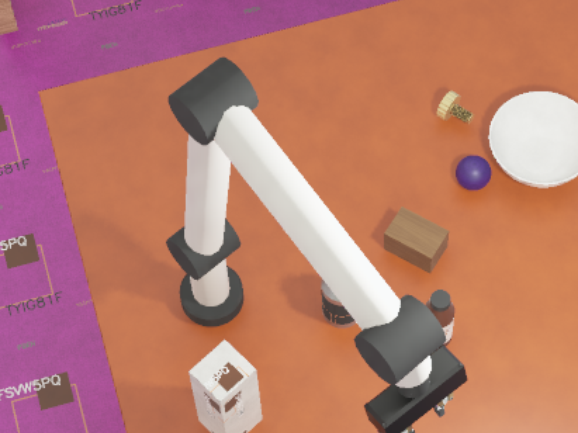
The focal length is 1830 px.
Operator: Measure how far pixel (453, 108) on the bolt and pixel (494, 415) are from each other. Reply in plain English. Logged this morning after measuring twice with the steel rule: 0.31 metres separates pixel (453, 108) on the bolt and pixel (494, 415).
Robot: I get 0.31 metres.
